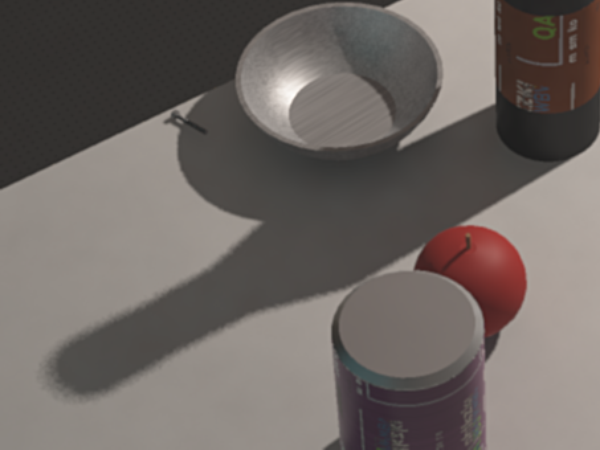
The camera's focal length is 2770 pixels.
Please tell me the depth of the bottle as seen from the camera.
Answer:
1.47 m
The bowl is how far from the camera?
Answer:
1.6 m
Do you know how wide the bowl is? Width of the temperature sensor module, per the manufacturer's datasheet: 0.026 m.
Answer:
0.12 m
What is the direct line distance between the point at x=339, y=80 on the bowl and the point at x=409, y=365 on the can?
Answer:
0.31 m
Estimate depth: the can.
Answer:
1.32 m
